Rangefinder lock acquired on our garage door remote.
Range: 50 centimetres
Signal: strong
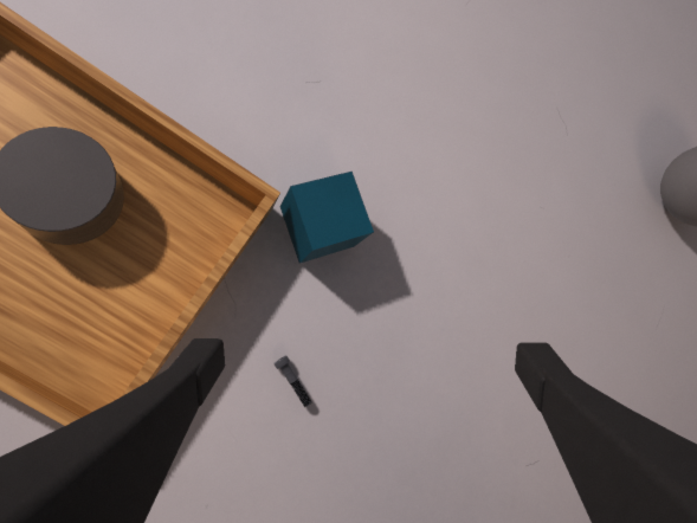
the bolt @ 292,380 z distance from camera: 24.5 centimetres
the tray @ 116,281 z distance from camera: 23.4 centimetres
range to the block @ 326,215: 23.8 centimetres
